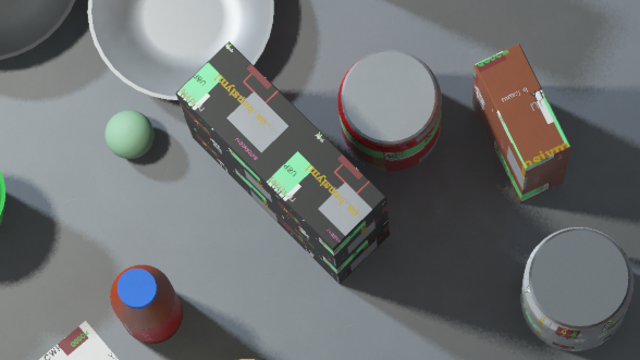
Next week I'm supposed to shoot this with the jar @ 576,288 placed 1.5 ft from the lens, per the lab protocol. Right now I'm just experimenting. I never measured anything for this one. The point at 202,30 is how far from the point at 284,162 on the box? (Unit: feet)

0.8 ft

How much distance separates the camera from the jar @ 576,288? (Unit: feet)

9.3 ft

